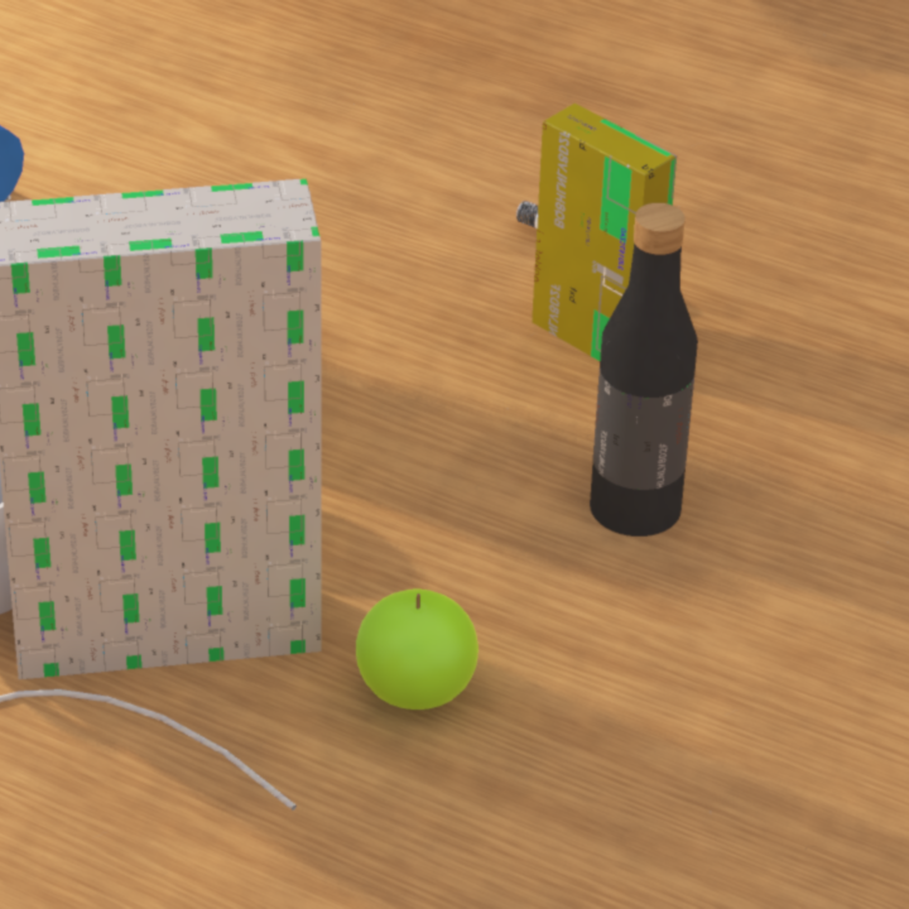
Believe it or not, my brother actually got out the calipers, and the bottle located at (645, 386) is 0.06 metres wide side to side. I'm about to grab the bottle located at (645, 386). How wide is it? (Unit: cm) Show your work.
Real span = 6.0 cm (from the question)
There's nothing to calculate: the width is 6.0 cm.
